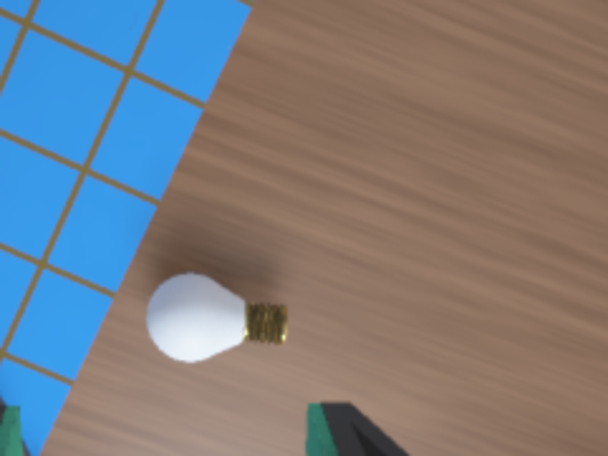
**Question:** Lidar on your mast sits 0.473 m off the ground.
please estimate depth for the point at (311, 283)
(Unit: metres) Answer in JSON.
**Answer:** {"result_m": 0.278}

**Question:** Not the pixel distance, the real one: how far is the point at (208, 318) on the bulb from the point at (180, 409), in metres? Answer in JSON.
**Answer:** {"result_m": 0.045}

